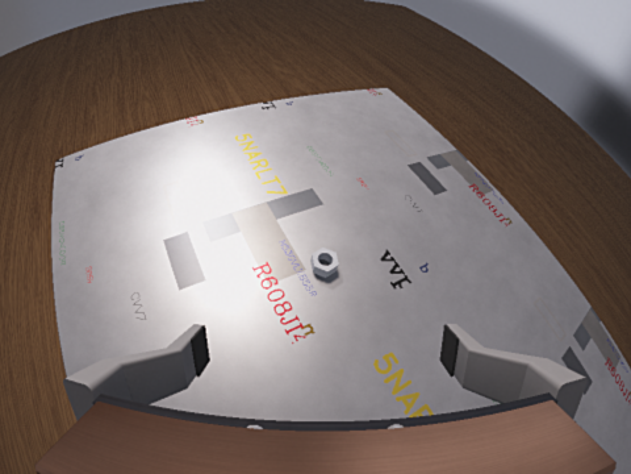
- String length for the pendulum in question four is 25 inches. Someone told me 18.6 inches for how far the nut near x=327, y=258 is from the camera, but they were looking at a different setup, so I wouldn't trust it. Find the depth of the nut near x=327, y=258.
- 13.6 inches
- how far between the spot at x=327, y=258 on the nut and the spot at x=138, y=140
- 13.1 inches
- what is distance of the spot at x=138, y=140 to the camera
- 16.6 inches
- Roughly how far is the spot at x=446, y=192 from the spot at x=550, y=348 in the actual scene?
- 10.5 inches
